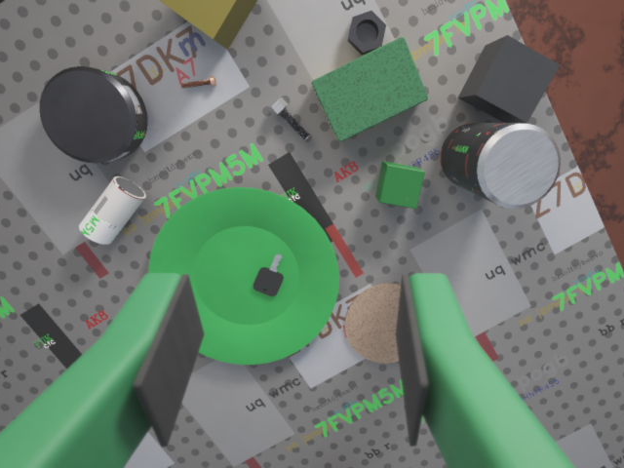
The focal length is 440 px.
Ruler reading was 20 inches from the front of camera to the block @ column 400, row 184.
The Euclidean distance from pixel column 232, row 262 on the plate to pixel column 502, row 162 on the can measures 13.8 inches.
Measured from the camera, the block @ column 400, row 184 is 20 inches away.
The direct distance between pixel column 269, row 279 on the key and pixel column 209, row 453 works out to 11.5 inches.
